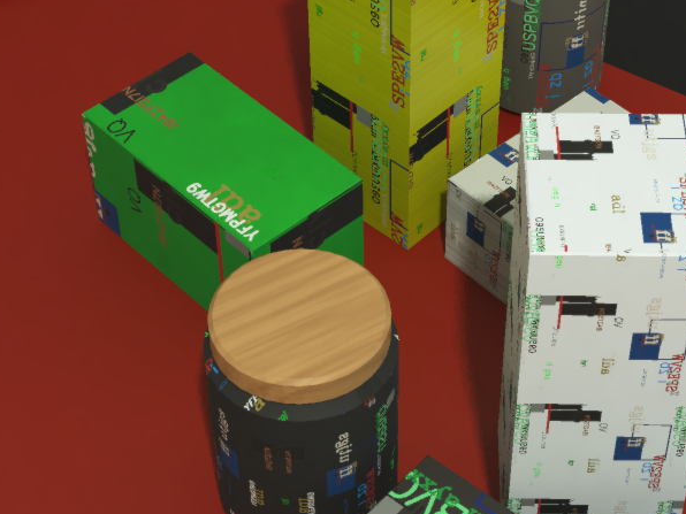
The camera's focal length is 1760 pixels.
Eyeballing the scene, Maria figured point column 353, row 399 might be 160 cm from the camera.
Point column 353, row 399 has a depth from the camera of 69.8 cm.
